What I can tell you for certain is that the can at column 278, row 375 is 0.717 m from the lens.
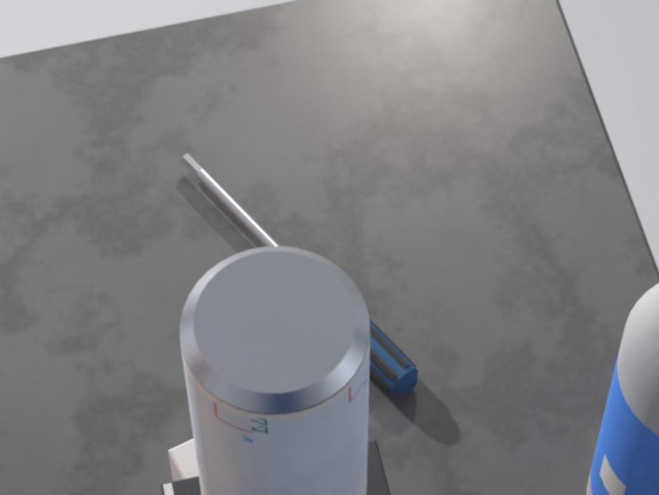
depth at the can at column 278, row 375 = 0.717 m
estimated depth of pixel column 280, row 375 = 0.717 m
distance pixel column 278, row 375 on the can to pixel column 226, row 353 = 0.02 m
